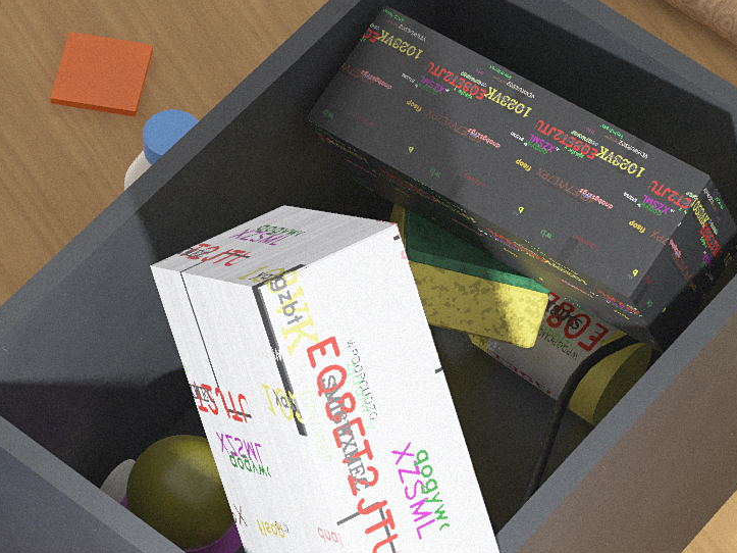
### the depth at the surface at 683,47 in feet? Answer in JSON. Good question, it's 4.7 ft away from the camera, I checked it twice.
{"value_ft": 4.7}

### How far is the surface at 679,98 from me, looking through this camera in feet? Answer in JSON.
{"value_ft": 4}

